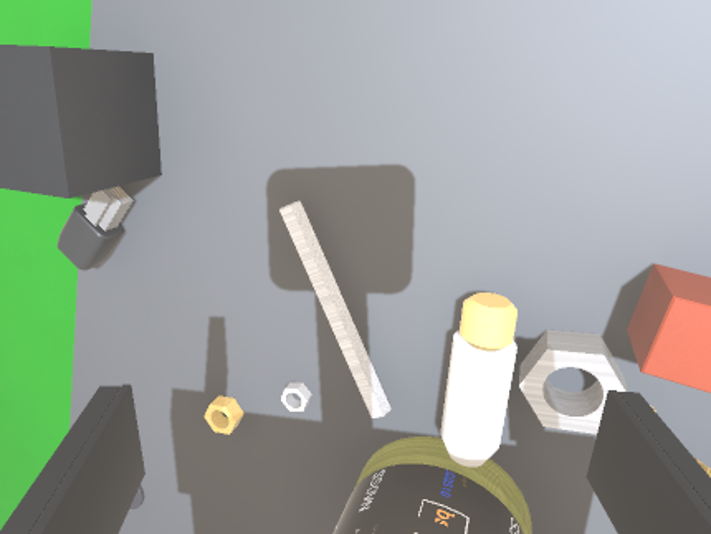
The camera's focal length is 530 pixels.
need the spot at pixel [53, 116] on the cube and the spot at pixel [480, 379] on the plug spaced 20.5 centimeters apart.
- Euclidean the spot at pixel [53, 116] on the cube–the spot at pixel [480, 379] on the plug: 14.4 centimeters
